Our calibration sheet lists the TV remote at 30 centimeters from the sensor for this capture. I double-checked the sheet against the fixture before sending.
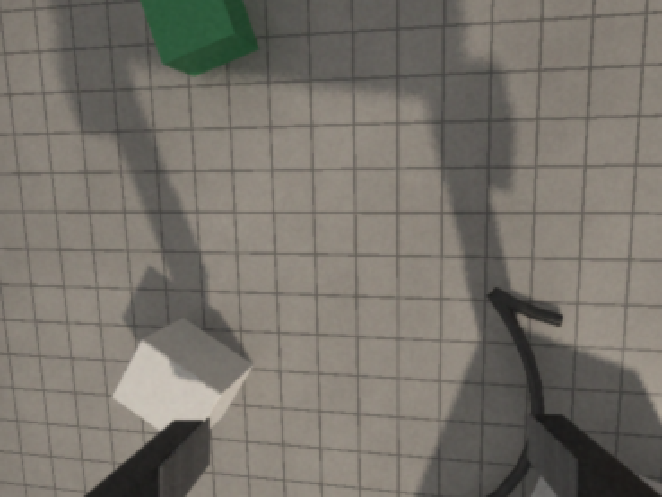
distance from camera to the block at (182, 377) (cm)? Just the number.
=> 17.3
